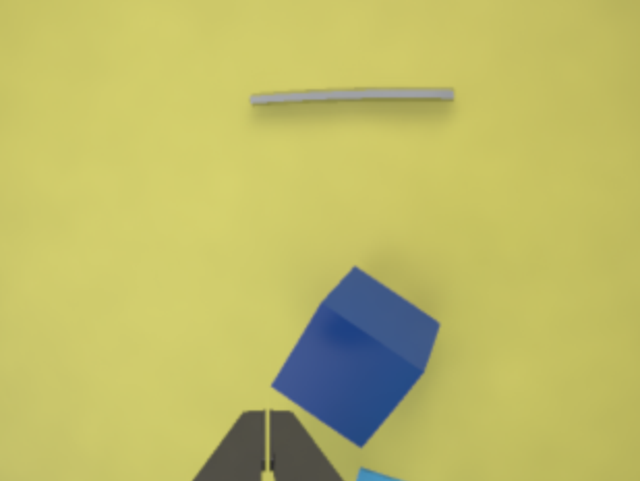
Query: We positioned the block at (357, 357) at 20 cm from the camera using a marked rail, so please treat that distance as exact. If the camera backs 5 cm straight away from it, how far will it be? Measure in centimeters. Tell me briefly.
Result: That would be 25 cm.
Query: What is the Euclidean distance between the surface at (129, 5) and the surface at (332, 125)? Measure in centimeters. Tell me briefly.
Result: I get 12.4 cm.
